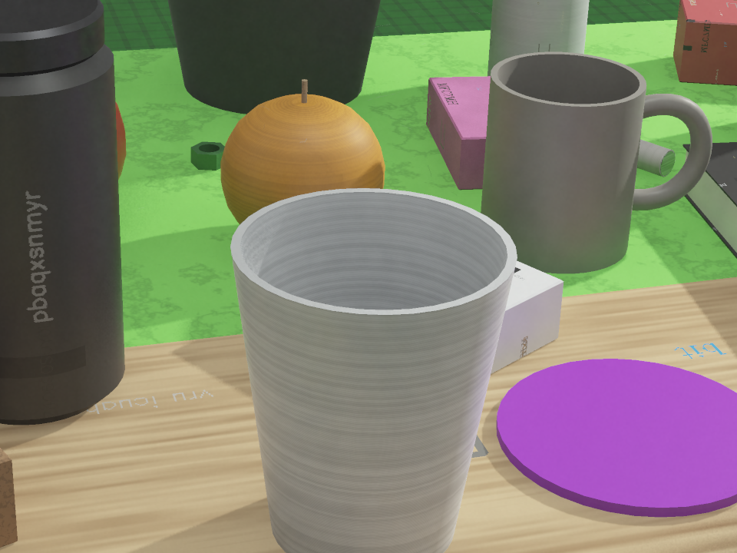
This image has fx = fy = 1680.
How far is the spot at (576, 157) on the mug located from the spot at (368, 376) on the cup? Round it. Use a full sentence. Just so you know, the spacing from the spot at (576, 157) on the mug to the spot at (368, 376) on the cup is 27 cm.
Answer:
From the spot at (576, 157) on the mug to the spot at (368, 376) on the cup it is 27 cm.
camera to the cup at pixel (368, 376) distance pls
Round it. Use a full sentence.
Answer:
The camera depth at the cup at pixel (368, 376) is 53 cm.
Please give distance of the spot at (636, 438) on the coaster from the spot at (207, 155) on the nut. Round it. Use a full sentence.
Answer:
The direct distance between the spot at (636, 438) on the coaster and the spot at (207, 155) on the nut works out to 32 cm.
